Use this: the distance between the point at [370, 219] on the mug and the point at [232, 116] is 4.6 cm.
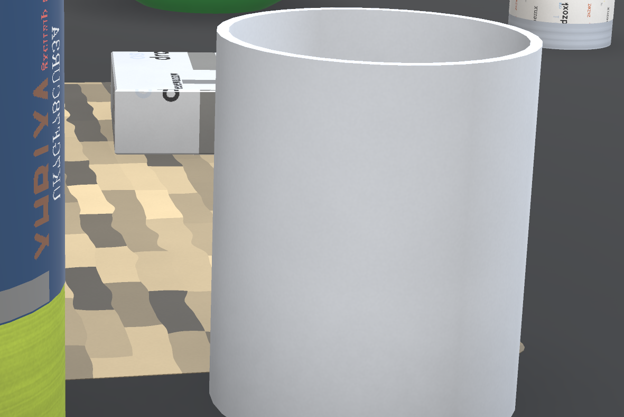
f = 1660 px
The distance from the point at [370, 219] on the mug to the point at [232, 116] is 4.6 cm.
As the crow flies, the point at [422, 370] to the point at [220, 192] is 7 cm.
